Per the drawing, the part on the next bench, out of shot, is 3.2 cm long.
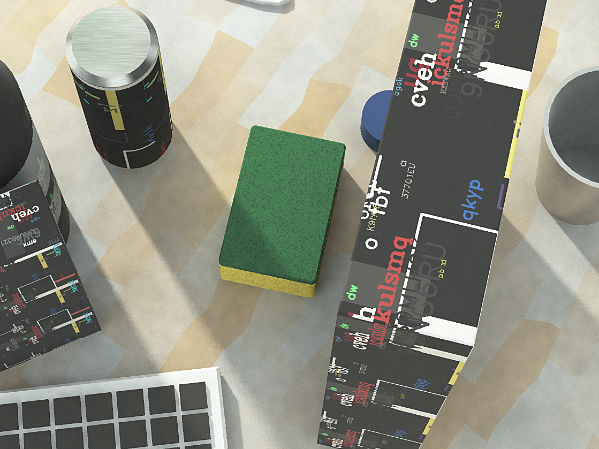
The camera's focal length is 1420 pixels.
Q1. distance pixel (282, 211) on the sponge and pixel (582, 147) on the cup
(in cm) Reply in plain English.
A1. Measured point to point, pixel (282, 211) on the sponge and pixel (582, 147) on the cup are 20.8 cm apart.

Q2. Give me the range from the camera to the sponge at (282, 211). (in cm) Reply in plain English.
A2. The sponge at (282, 211) sits 88.2 cm from the camera.

